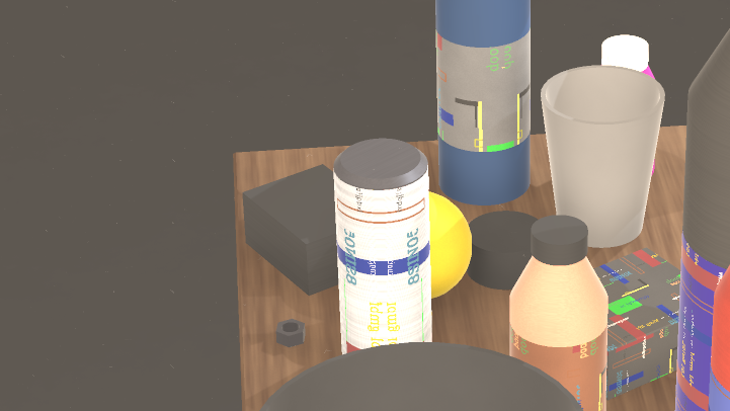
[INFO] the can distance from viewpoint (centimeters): 135
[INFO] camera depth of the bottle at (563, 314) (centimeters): 127
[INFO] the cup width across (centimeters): 7
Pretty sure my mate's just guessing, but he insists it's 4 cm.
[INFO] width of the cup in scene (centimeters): 7
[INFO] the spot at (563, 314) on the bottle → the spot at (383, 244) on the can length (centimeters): 13
